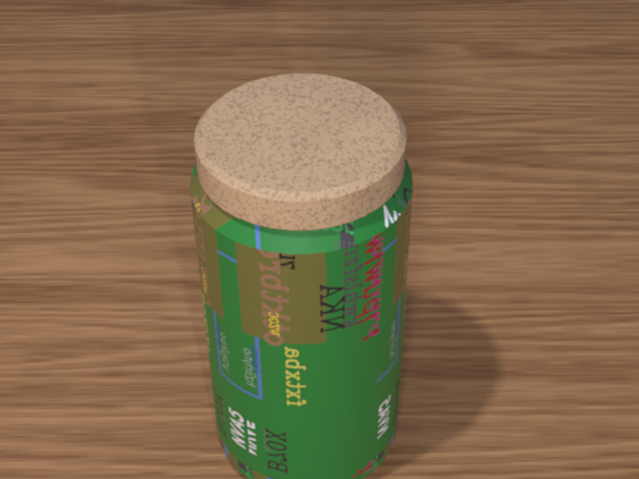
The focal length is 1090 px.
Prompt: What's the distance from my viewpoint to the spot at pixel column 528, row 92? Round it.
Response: around 61 centimeters

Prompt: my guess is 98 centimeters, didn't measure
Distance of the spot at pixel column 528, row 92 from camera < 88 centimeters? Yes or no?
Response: yes

